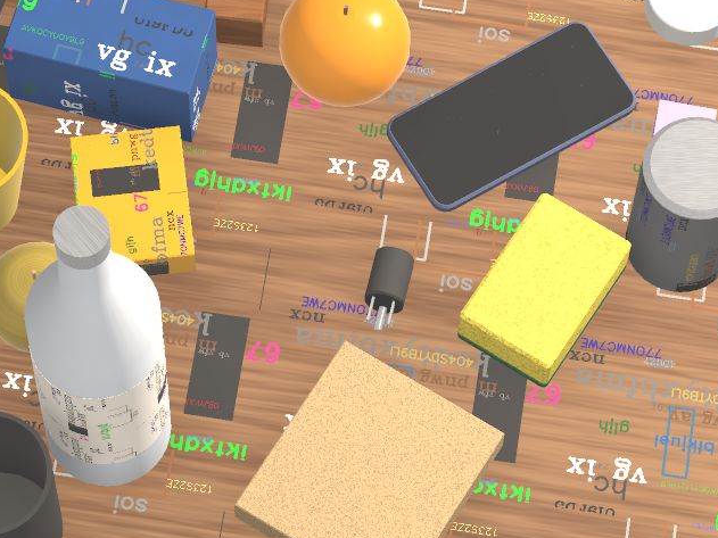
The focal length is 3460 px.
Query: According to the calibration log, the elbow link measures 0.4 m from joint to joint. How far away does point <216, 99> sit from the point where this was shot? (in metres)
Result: 2.2
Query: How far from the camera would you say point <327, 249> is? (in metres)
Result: 2.1
